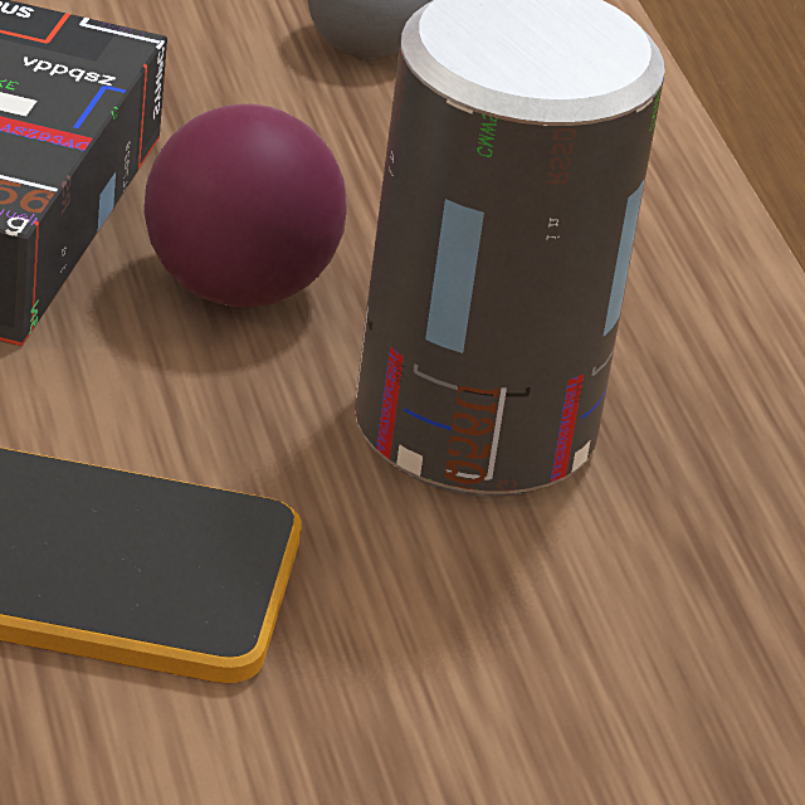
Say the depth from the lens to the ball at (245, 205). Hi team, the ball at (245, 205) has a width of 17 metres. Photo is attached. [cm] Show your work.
17 metres can't be right, so I'll go by the picture.
True size ≈ 5.5 cm
Opposite edges: (155, 161), (335, 251)
Apparent size = sqrt((335 - 155)^2 + (251 - 161)^2) = 201 px
Focal length ≈ 3230 px
Depth = focal length * true size / apparent size = 3230 * 5.5 / 201 = 88.4 cm
